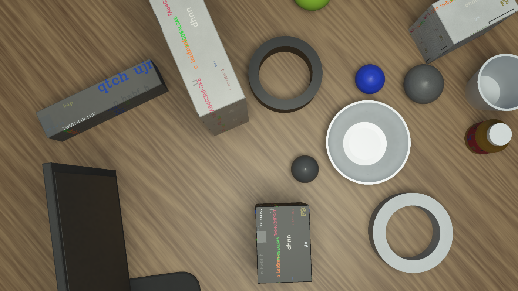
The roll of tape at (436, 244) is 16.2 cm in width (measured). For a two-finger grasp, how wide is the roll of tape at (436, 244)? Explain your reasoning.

True size = 16.2 cm (from the question)
There's nothing to calculate: the width is 16.2 cm.
